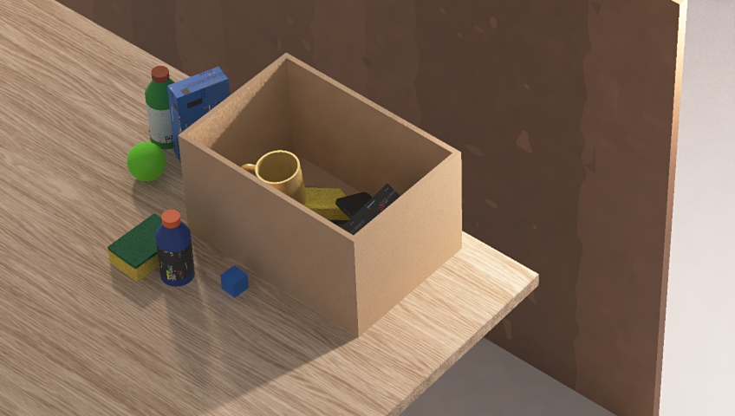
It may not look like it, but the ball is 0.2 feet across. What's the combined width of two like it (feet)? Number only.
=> 0.4
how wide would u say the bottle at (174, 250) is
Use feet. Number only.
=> 0.2
